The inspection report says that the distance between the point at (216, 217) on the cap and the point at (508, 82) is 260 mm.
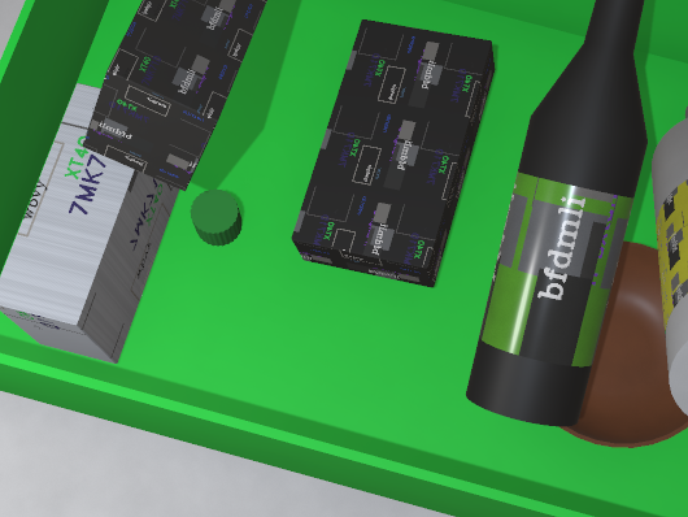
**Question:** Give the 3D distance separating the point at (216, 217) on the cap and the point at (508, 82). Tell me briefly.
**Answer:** It's 260 mm, as stated.

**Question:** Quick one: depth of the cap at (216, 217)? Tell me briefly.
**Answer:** That's 885 mm.

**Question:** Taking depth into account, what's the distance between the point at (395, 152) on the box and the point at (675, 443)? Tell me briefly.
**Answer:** Straight line: 298 mm.

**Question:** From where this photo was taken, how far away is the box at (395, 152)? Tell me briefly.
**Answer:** 875 mm from the camera.

